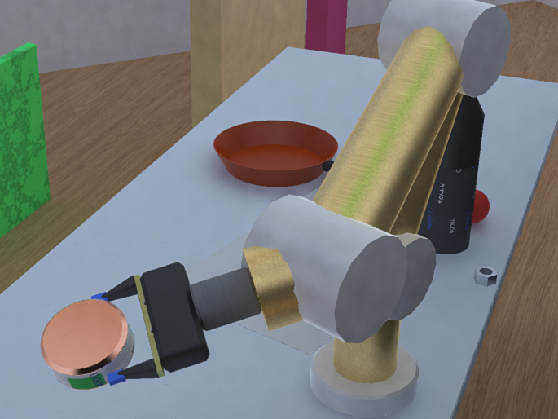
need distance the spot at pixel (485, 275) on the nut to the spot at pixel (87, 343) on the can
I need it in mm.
830 mm

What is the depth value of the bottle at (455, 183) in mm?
1672 mm

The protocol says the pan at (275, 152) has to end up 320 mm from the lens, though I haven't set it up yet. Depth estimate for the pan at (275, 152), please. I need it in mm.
2076 mm

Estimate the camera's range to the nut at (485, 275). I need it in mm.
1639 mm

